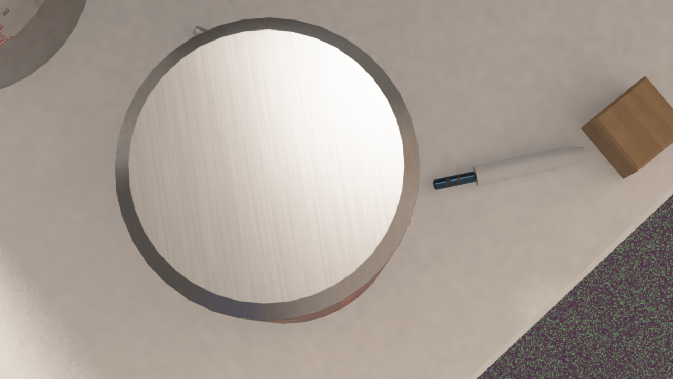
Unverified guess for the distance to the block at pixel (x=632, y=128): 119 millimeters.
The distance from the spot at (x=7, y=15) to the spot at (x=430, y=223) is 147 millimeters.
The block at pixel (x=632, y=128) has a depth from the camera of 392 millimeters.
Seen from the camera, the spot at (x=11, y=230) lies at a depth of 411 millimeters.
